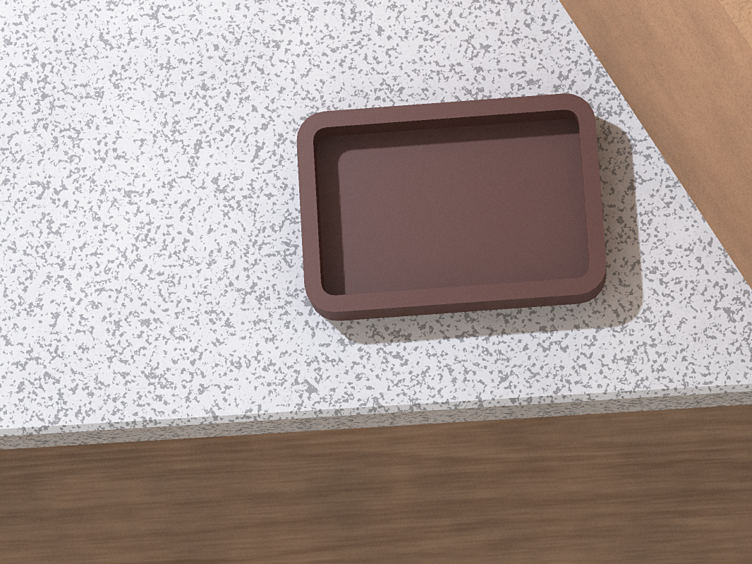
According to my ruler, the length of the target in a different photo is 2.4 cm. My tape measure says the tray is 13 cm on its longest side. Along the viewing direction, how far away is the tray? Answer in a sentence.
The range from the camera to the tray is 134.7 cm.
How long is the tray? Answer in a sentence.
Along its longest axis, the tray measures 13 cm.
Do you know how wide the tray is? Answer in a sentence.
The width across the tray works out to 9.2 cm.
